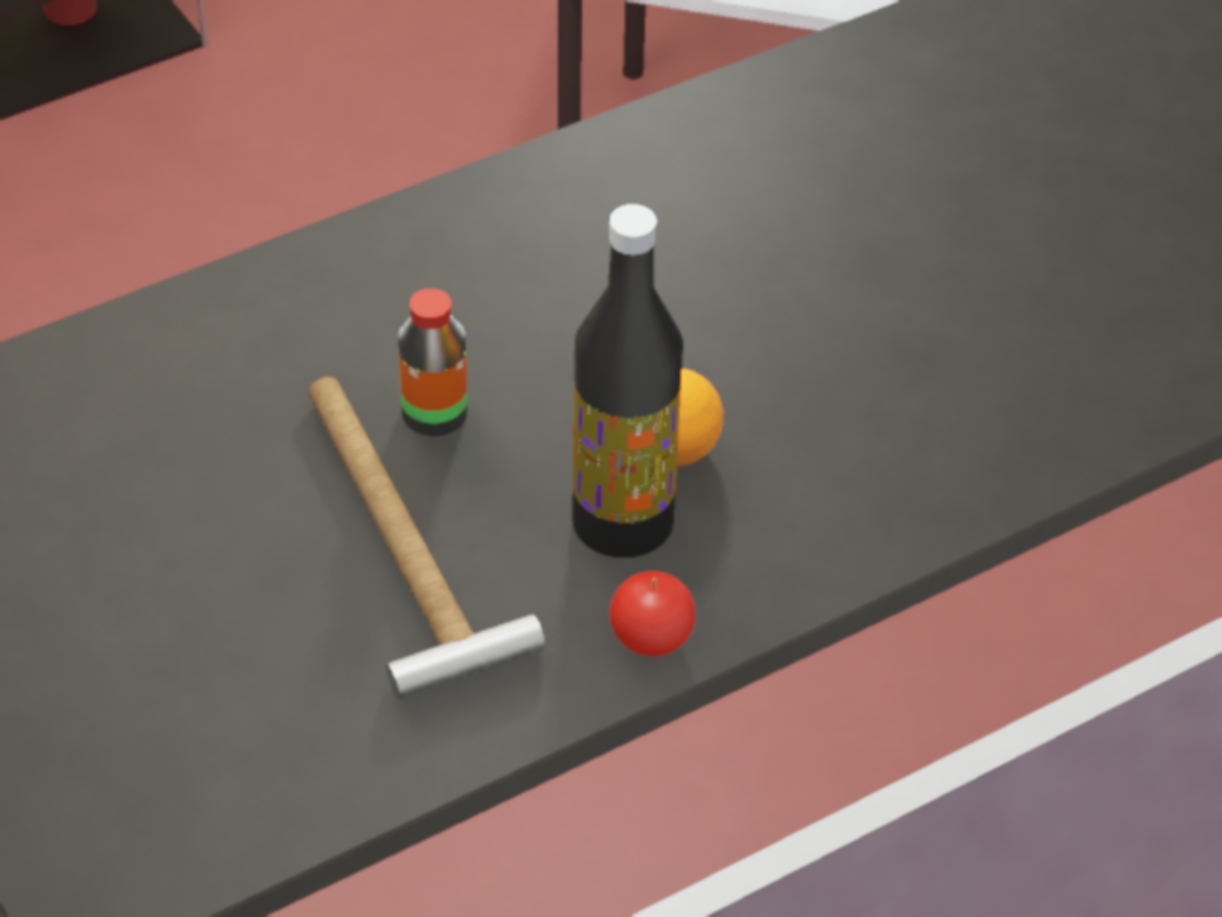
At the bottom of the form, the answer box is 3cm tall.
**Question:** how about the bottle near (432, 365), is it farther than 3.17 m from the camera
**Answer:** No

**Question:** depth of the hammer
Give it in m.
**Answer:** Approx. 1.97 m

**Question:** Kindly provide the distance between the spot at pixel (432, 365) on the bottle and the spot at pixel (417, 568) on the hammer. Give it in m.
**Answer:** Approx. 0.16 m

